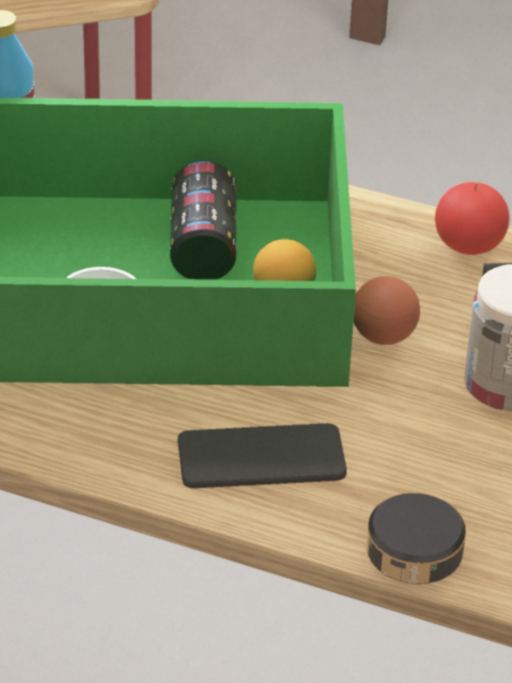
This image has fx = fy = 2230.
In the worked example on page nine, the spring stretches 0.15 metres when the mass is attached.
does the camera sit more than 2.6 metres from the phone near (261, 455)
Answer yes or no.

No

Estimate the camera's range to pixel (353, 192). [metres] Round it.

2.4 metres

